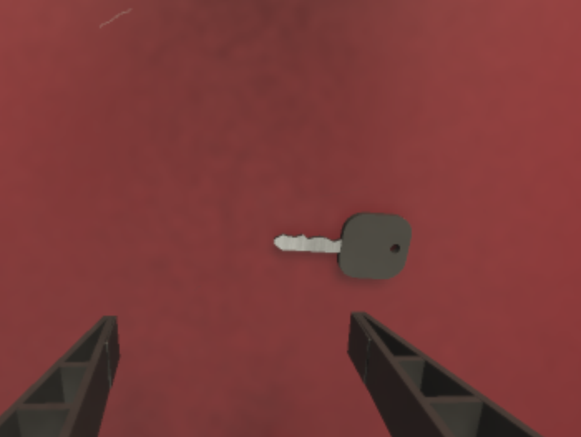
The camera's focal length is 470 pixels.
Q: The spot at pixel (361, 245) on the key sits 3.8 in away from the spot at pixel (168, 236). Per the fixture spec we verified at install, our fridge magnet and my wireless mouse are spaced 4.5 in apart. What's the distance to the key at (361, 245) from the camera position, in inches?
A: 9.8 in
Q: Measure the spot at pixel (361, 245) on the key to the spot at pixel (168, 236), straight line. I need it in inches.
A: 3.8 in
